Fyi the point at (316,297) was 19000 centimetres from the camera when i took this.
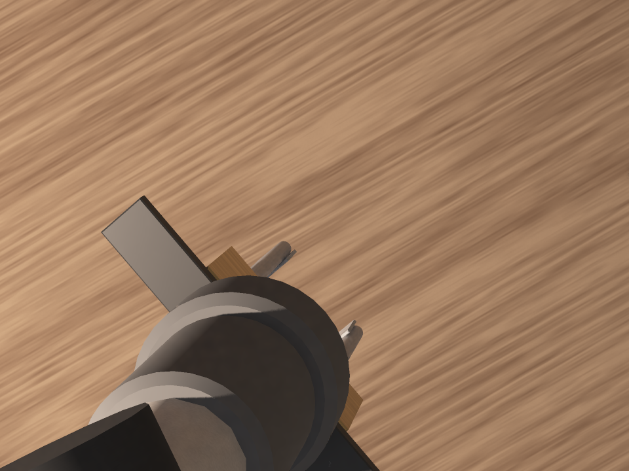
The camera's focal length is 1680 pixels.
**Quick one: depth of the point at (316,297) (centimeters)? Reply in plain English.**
Roughly 89.2 centimetres. The 19000 centimetres figure must have the wrong number or unit.

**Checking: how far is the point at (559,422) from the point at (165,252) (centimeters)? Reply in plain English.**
About 39.8 centimetres, straight-line.

